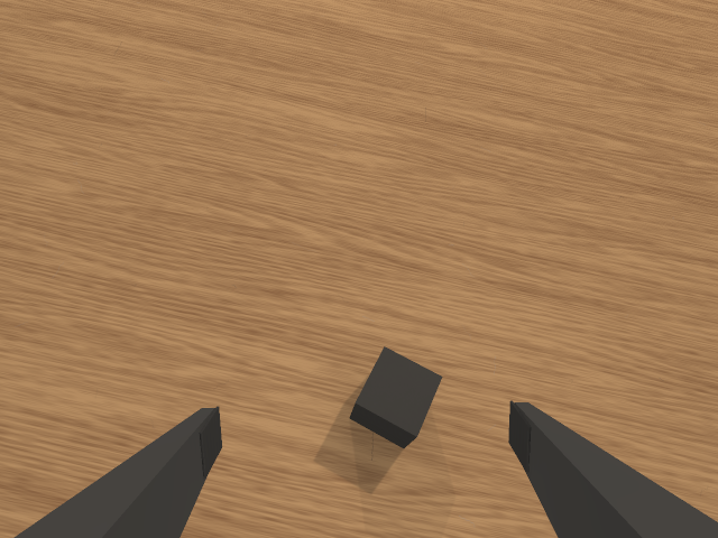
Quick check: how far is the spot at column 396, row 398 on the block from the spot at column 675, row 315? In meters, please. 0.199 m
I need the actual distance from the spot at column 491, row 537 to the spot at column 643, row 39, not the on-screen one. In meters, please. 0.483 m
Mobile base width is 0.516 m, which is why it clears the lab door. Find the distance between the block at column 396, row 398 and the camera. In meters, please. 0.2 m
